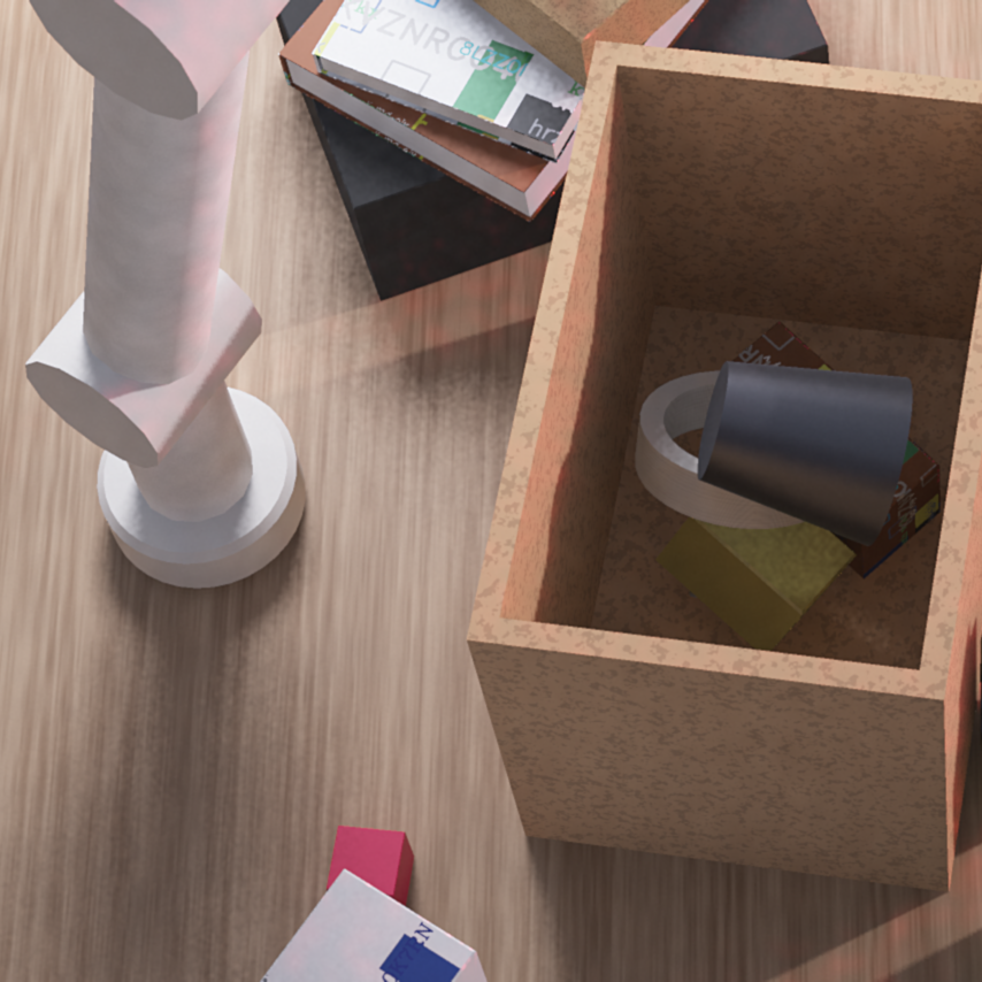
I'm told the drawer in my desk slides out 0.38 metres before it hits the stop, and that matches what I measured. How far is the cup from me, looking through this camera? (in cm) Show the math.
Real span: about 9.0 cm
Endpoints: (706, 416), (901, 465)
Span in the image = sqrt((901 - 706)^2 + (465 - 416)^2) = 201 px
Focal length: about 3670 px
Depth = focal length * real span / span in the image = 3670 * 9.0 / 201 = 164.3 cm
